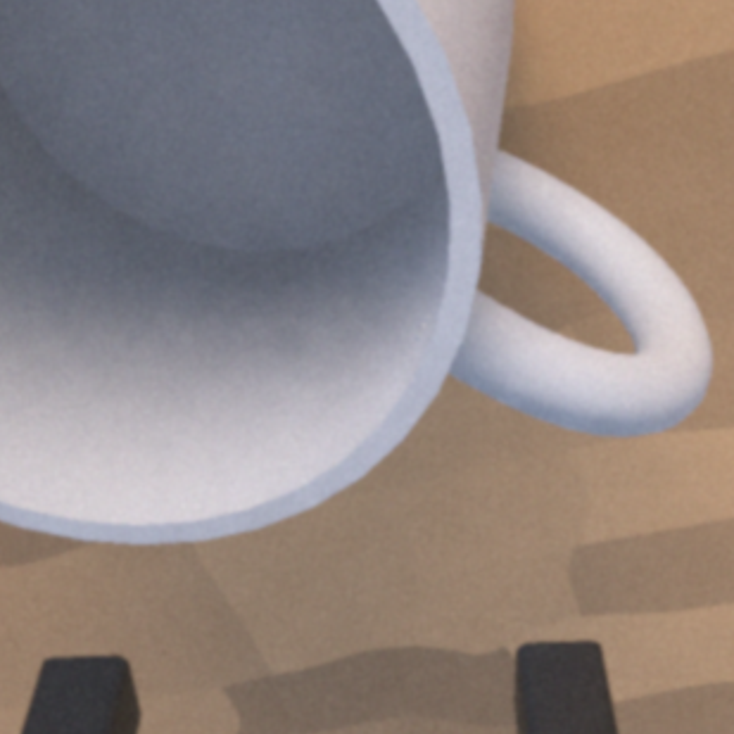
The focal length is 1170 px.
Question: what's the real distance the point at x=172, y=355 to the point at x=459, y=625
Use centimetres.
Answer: About 10.4 cm

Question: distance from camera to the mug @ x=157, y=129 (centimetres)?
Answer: About 19.1 cm

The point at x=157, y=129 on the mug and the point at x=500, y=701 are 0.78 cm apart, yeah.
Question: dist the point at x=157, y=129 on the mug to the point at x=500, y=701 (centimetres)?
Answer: 0.78 cm can't be right. It looks like about 14.4 cm.

